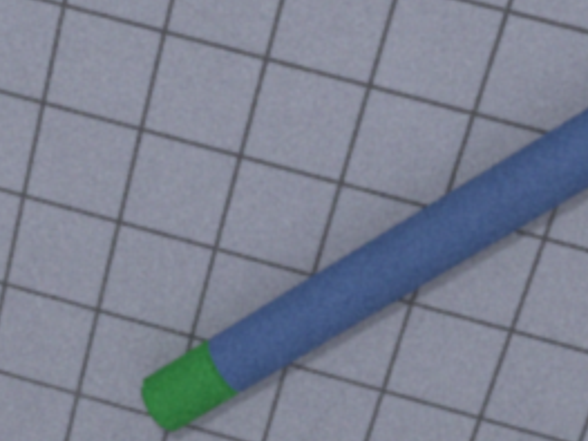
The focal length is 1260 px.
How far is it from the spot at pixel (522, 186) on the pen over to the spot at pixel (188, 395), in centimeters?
That's roughly 6.2 centimetres.
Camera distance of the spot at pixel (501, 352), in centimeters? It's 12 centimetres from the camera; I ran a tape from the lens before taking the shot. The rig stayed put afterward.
The stated value is 12 centimetres.
